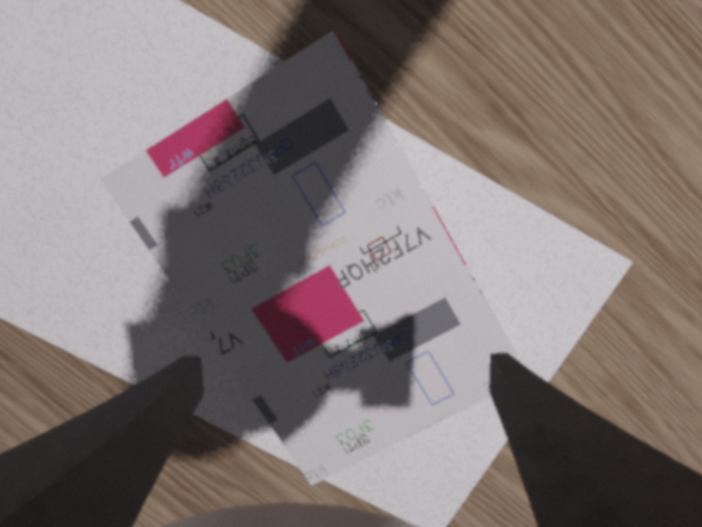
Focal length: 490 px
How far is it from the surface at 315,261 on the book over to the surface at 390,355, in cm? 6 cm.
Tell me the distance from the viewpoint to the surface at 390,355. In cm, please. 24.5 cm.
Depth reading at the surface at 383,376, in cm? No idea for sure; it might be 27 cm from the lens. 24.9 cm.
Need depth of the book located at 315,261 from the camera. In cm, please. 23.6 cm.
